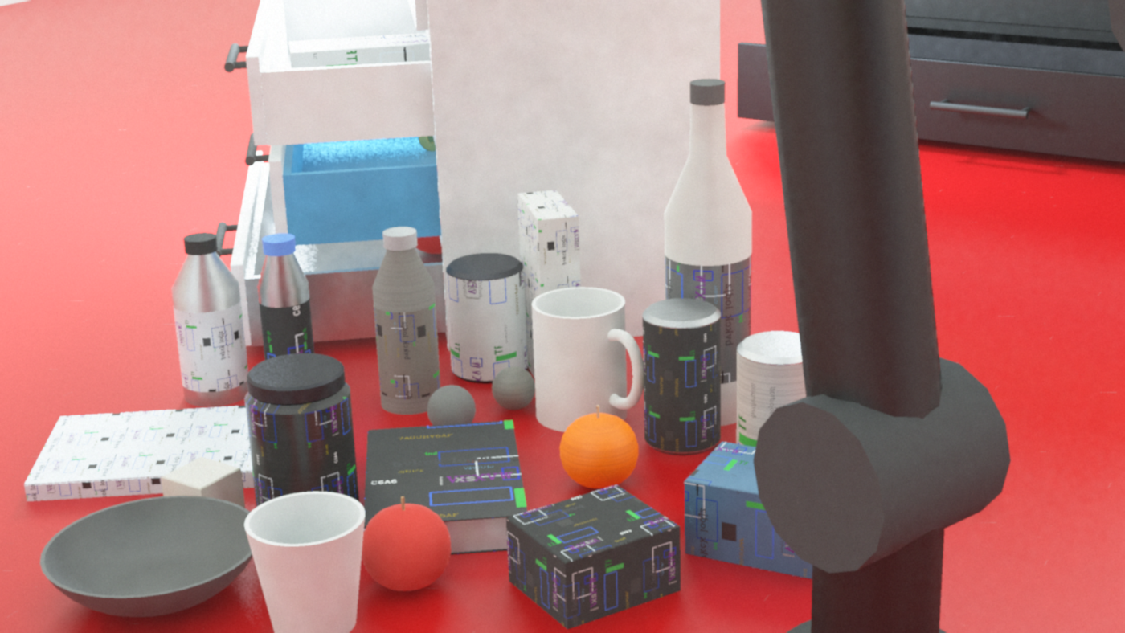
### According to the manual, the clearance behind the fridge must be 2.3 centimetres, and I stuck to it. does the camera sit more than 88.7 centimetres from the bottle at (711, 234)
yes

